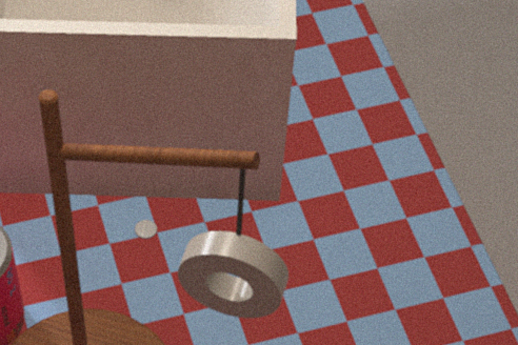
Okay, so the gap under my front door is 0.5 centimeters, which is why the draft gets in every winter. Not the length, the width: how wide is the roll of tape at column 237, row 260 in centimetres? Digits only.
6.9
